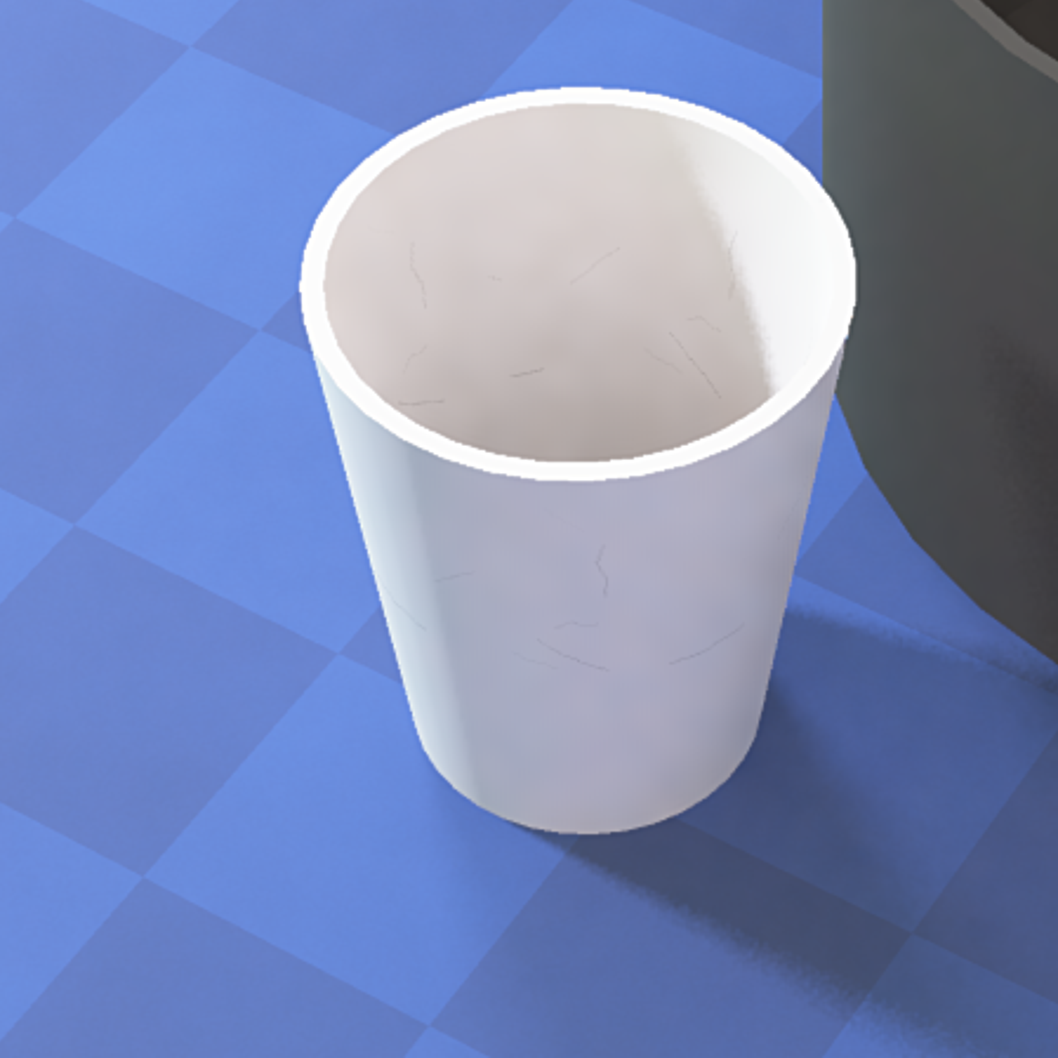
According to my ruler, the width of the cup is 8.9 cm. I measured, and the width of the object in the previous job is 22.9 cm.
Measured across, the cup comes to 8.9 cm.
